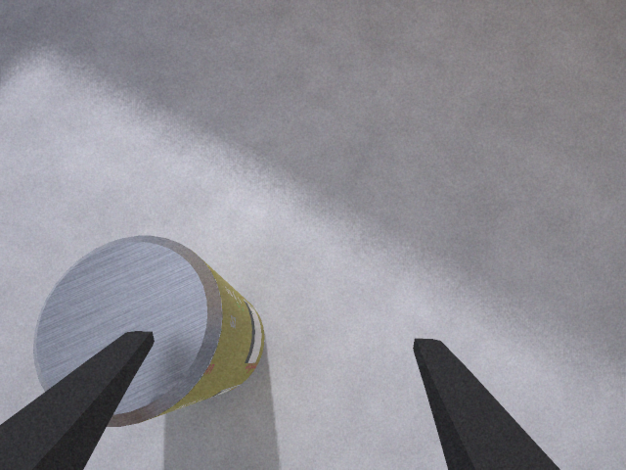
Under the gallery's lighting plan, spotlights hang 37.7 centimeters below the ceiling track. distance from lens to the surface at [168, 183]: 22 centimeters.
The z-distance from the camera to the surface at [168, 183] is 22 centimeters.
